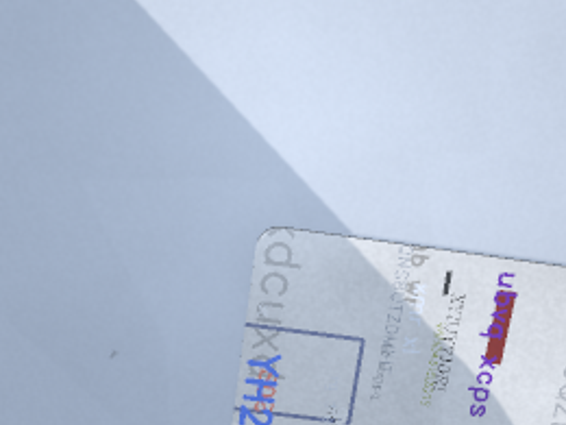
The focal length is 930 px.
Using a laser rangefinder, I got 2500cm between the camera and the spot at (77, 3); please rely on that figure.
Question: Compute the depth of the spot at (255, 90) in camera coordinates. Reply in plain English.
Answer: Roughly 12.5cm.

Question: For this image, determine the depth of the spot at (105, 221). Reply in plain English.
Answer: 12.9cm or so.

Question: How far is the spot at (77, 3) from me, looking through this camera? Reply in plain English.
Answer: It looks closer to 12.3cm, so I'd double-check that 2500cm.

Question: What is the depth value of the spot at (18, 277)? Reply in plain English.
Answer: Estimated at 13cm.

